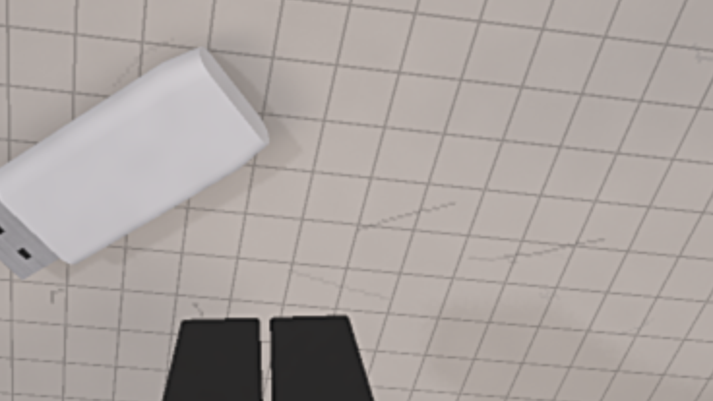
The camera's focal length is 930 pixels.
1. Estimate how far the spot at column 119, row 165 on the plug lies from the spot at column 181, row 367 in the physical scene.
approximately 0.045 m
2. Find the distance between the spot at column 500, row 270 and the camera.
approximately 0.164 m
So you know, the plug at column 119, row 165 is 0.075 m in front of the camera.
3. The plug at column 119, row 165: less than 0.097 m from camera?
yes
